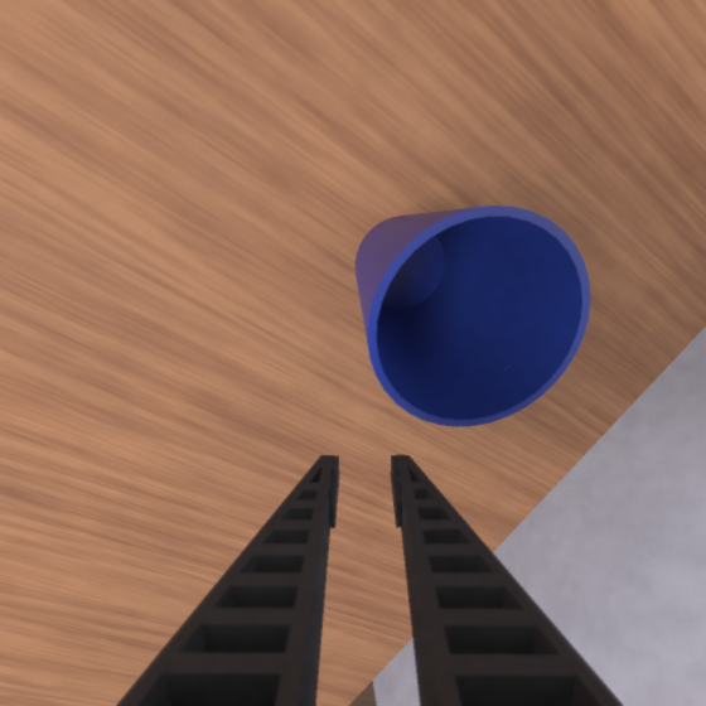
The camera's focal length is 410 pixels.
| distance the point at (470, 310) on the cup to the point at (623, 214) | 12.5 cm |
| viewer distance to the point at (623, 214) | 24.6 cm |
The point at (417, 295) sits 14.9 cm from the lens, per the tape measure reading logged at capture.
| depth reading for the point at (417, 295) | 14.9 cm |
